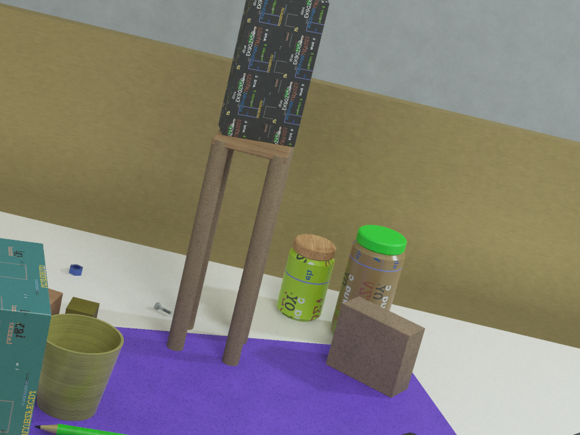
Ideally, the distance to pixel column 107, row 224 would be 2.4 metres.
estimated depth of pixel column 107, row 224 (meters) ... 2
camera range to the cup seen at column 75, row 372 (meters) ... 1.4
